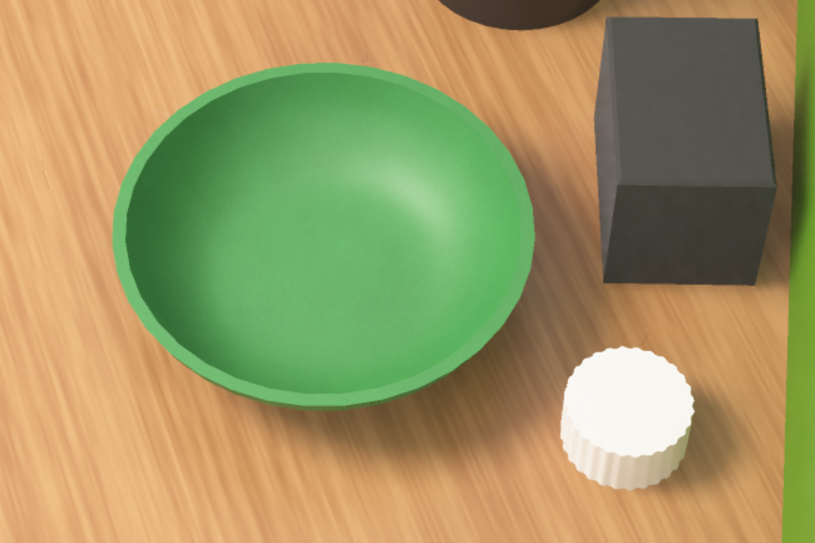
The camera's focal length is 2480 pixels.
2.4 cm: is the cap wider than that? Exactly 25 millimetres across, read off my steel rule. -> Yep.
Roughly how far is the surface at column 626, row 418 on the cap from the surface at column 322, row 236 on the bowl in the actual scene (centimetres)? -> Around 8 cm.
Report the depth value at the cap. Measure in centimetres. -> Around 49.3 cm.
